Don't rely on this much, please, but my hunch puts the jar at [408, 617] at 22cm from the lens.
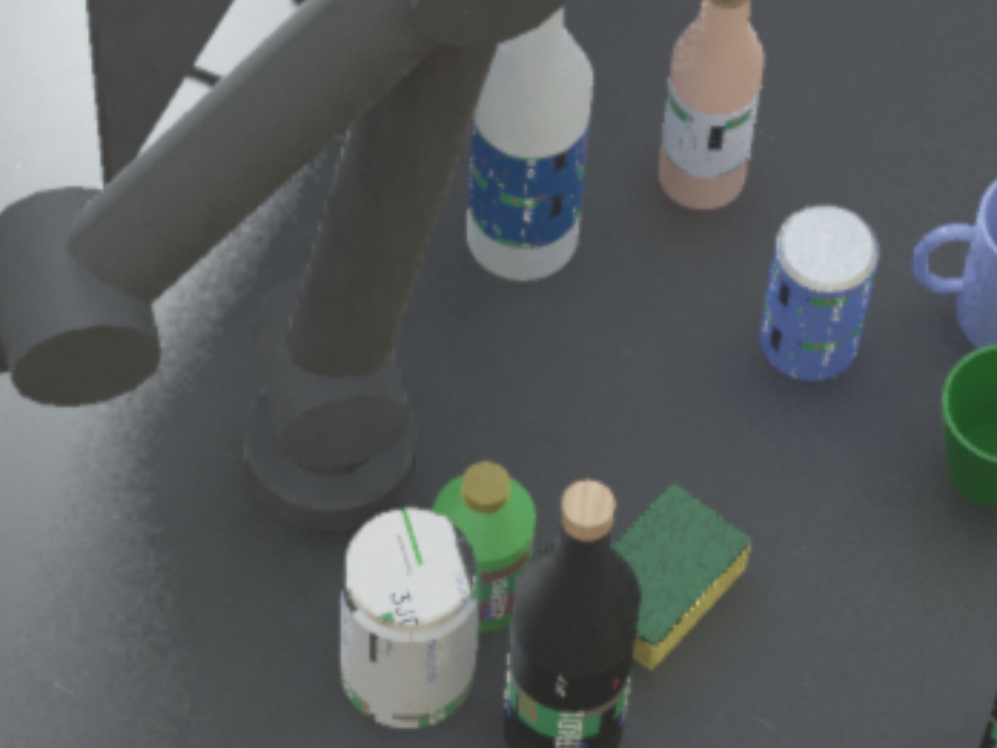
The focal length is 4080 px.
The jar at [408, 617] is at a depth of 248cm.
